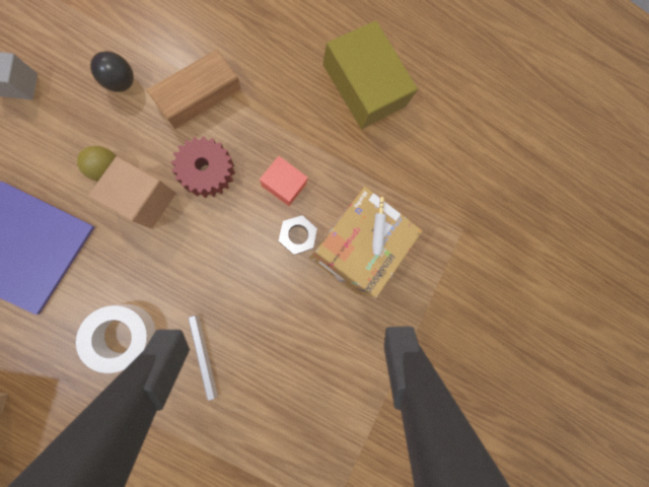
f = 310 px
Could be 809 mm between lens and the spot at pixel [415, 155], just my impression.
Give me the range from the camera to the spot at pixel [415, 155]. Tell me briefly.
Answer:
Depth: 334 mm.
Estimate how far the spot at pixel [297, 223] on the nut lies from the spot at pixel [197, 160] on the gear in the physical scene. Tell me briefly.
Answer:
My estimate is 110 mm.
